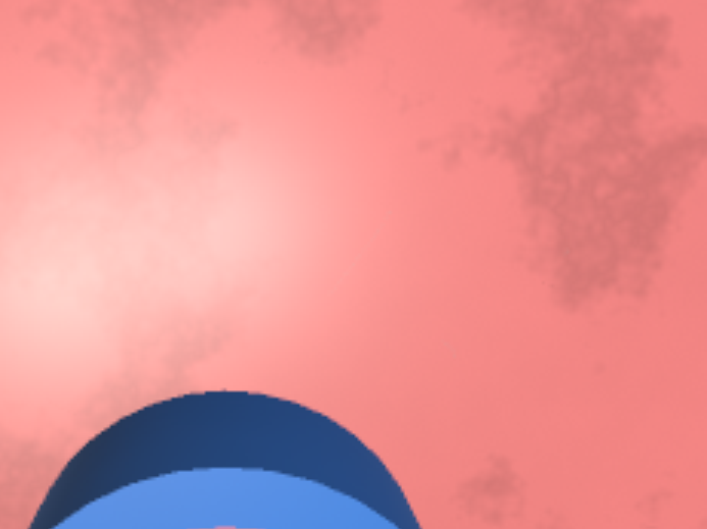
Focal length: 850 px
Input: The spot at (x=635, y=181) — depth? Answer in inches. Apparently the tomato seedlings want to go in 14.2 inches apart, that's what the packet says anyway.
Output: 8.3 inches
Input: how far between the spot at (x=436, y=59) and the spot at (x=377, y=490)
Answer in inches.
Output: 3.8 inches
